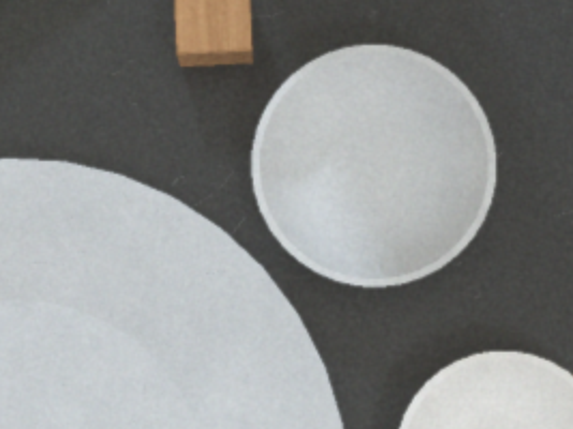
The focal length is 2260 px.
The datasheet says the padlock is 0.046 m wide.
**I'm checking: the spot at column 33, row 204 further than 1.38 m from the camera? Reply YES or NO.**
NO

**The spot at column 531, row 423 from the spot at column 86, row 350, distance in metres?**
That's roughly 0.182 m.

